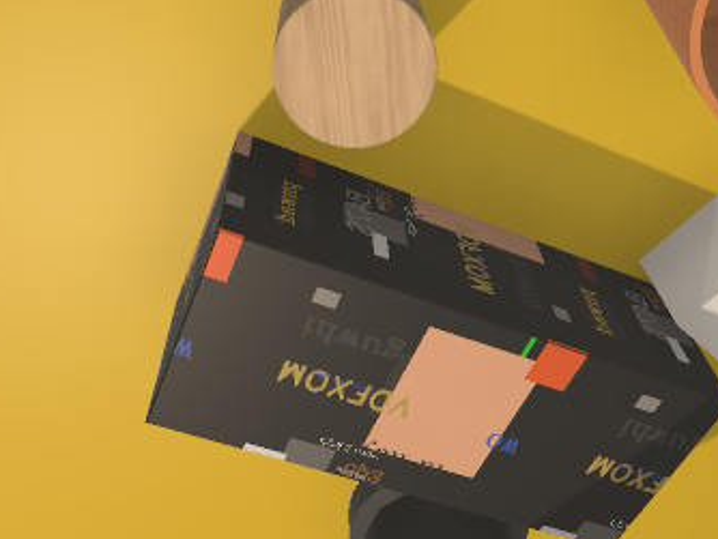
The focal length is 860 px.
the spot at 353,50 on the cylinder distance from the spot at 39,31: 121 millimeters
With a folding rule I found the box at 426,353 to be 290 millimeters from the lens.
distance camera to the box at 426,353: 290 millimeters
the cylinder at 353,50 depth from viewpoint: 264 millimeters
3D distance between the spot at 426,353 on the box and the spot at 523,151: 98 millimeters
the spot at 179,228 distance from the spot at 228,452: 123 millimeters
